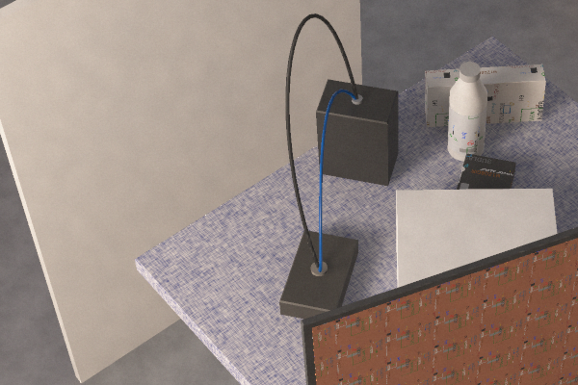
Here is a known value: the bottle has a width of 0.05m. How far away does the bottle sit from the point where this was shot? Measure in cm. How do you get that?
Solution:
Actual span = 5.0 cm (from the question)
Edge pixels: (449, 110), (485, 112)
Apparent span = √((485 − 449)² + (112 − 110)²) = 36 px
Focal length ≈ 1470 px
Distance from the camera = focal length × actual span / apparent span = 1470 × 5.0 / 36 = 204.2 cm
